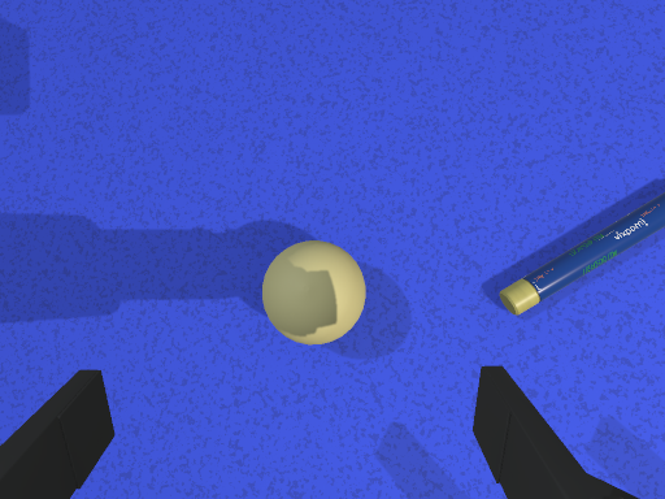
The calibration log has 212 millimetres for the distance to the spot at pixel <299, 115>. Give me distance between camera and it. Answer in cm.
Using the given value, 21.2cm.
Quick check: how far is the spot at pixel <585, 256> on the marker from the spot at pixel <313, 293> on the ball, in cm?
11.9cm
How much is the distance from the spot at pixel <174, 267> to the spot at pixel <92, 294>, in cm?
Straight line: 4.5cm.
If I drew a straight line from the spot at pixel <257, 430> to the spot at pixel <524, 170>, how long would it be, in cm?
17.7cm
